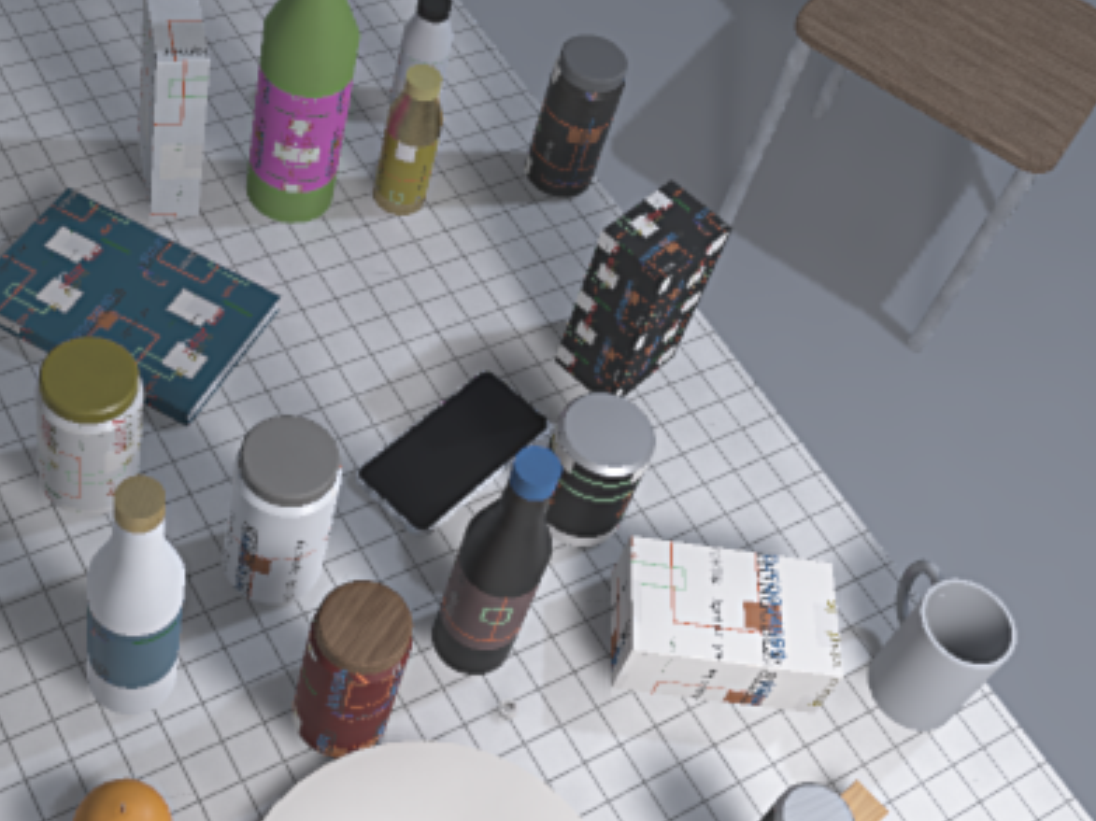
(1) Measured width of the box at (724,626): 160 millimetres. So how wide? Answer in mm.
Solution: 160
